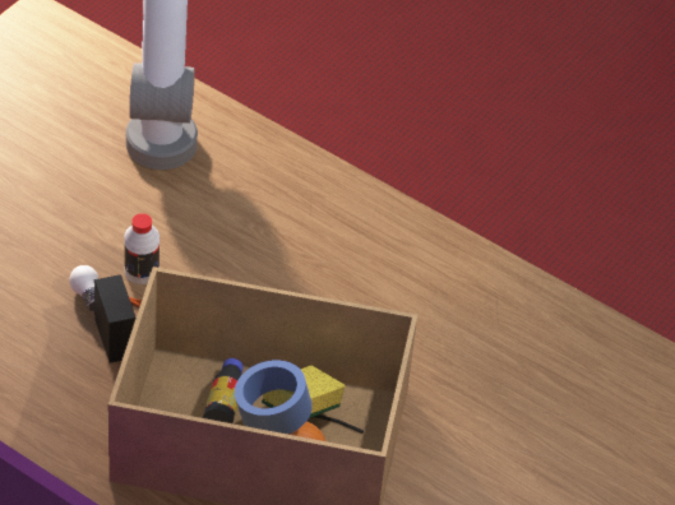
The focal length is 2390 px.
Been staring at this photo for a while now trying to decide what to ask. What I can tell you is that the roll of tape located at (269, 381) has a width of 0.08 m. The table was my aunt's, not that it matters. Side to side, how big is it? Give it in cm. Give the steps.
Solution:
Real span ≈ 8.0 cm (from the question)
So the width is 8.0 cm.
